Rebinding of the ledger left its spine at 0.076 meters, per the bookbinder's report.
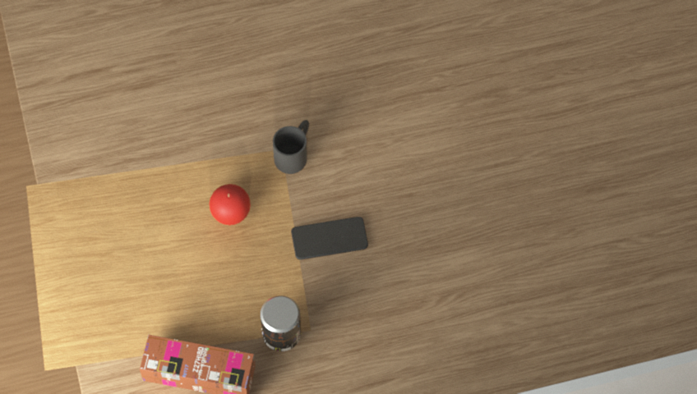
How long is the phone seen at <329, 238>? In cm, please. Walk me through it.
Distance from the camera ≈ 374.2 cm
Edges: (293, 243), (365, 232)
Span in the image = √((365 − 293)² + (243 − 232)²) = 73 px
Focal length ≈ 1920 px
Actual span = distance from the camera × span in the image ÷ focal length = 374.2 × 73 ÷ 1920 = 14.2 cm
